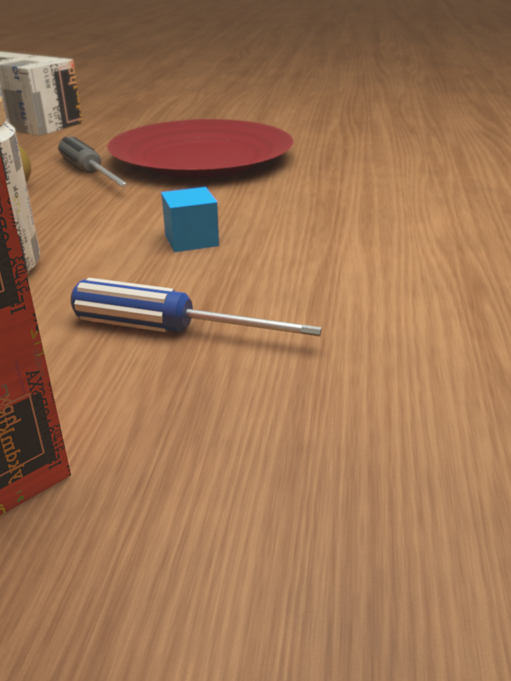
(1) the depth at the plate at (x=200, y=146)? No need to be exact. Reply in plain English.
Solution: Its depth is about 25in.
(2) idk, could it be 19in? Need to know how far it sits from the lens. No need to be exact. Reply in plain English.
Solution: Roughly 25in from the viewpoint.
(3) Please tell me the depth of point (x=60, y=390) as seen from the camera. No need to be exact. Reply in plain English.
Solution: About 12in.
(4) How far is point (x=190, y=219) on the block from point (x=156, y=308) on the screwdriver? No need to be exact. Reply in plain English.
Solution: 4in or so.
